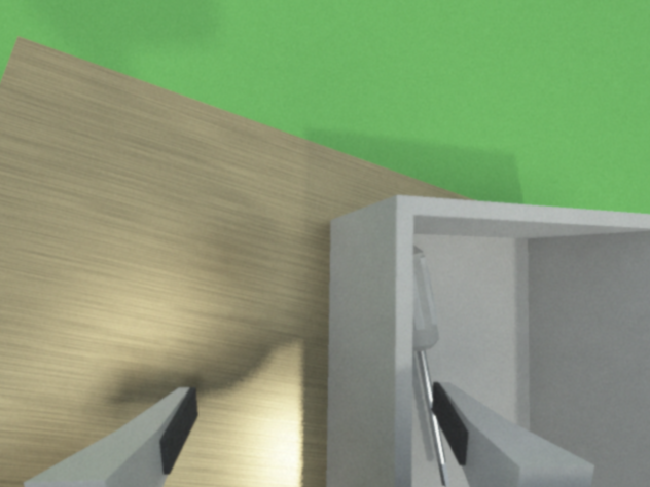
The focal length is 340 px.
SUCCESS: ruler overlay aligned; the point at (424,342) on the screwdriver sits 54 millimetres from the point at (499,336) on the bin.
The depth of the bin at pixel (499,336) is 161 millimetres.
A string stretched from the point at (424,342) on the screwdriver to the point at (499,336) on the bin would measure 54 millimetres.
